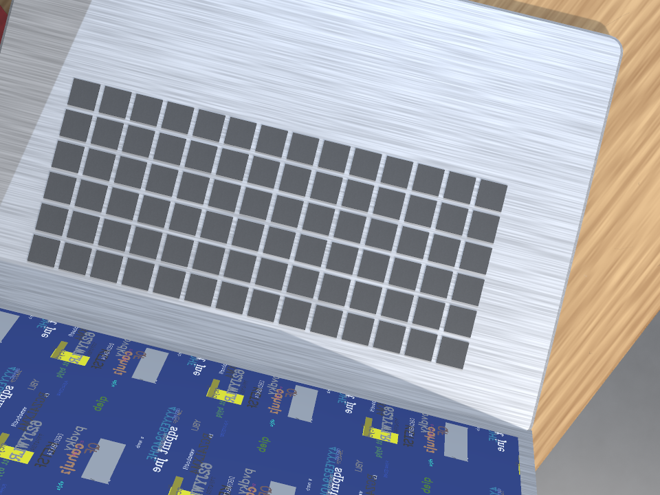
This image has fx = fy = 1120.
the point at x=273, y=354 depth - 65.4 cm
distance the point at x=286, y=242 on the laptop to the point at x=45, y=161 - 15 cm
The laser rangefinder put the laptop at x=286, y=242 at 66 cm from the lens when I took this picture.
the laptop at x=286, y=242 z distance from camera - 66 cm
